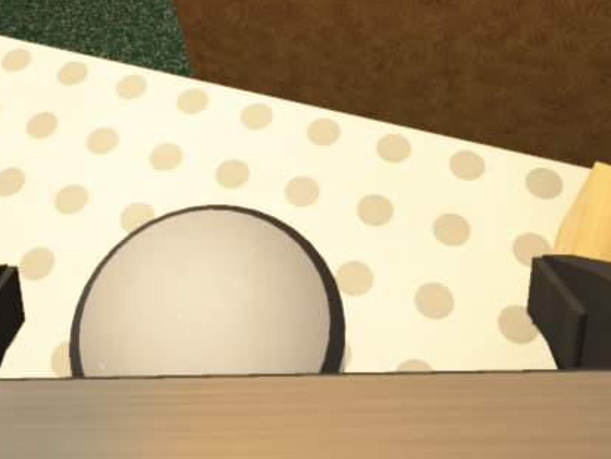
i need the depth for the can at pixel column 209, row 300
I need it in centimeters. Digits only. 19.3
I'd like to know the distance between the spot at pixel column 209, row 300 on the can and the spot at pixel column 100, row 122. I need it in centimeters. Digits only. 19.4
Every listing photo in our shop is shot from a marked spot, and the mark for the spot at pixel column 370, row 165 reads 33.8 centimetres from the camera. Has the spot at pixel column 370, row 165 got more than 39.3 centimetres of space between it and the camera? no
